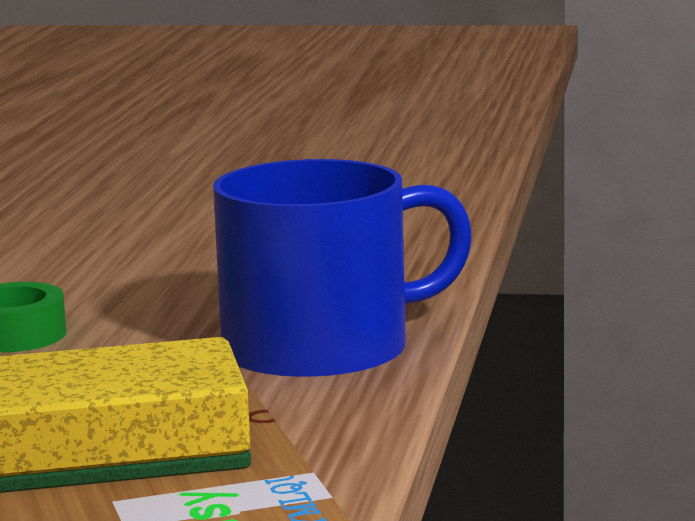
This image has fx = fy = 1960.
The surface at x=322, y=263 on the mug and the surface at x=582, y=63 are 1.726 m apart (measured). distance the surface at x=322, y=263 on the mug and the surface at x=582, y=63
1.726 m.

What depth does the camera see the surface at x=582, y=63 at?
Around 2.61 m.

